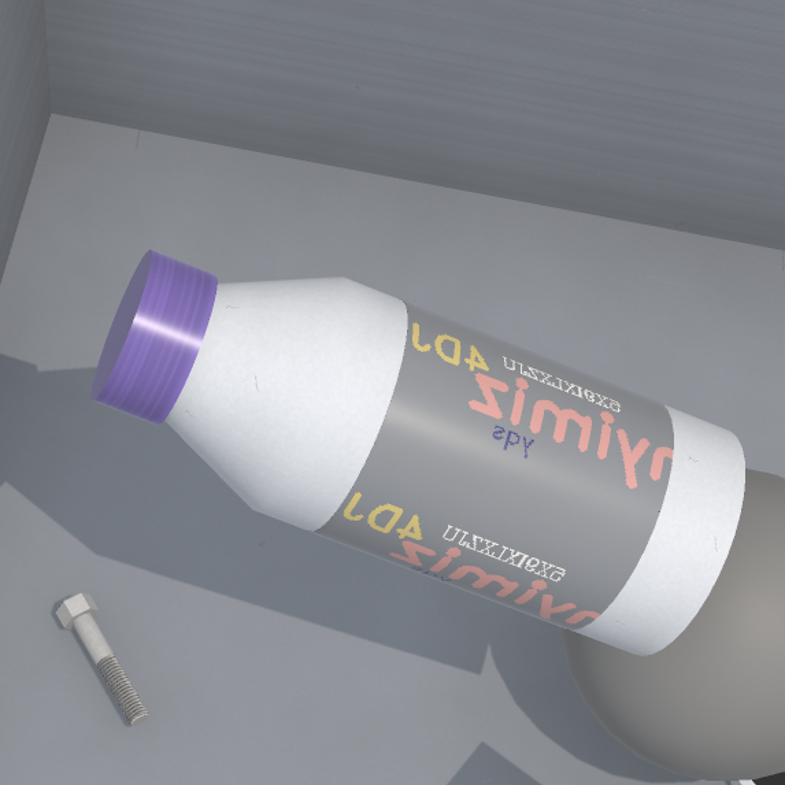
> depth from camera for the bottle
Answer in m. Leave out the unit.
0.385
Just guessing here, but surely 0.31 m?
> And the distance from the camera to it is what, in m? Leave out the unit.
0.385
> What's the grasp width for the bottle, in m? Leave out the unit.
0.046
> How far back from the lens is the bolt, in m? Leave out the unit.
0.487
